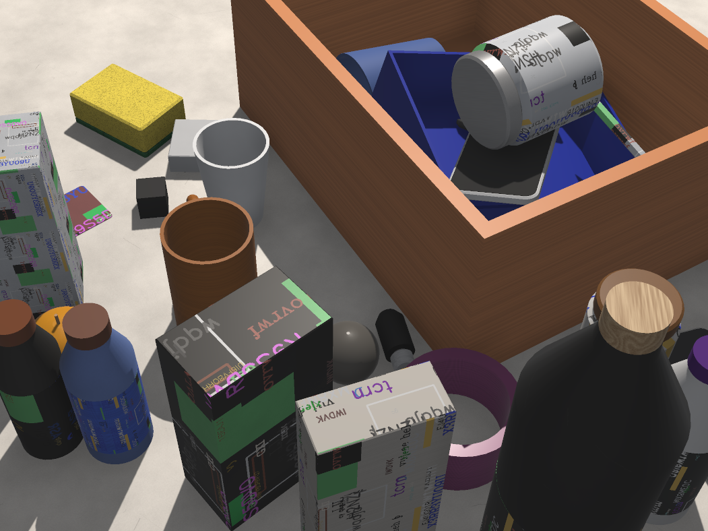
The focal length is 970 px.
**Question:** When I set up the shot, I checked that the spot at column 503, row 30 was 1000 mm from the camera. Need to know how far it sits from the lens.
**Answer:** 1000 mm.

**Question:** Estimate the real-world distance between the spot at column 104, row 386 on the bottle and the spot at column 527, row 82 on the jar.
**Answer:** 365 mm.

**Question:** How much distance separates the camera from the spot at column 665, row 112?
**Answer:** 835 mm.

